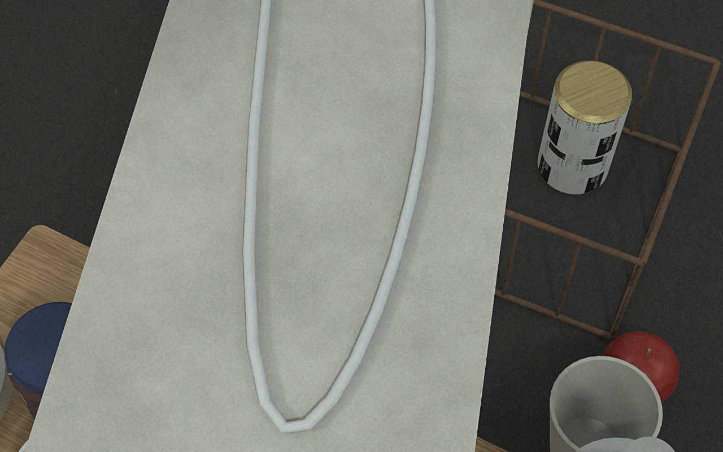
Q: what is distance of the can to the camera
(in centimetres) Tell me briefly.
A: The camera is 103.5 centimeters from the can.
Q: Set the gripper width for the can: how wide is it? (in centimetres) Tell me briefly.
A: Close to 6.4 centimeters.
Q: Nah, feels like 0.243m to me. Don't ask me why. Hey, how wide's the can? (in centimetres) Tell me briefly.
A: About 6.4 centimeters across.
